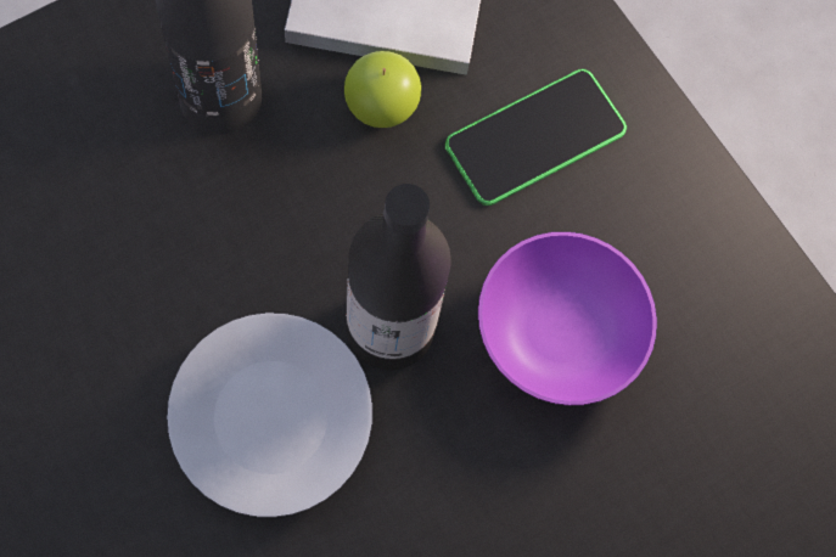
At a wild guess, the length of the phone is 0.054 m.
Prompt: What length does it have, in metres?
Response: Looks like 0.156 m.

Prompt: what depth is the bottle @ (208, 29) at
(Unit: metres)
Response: Roughly 1.099 m from the viewpoint.

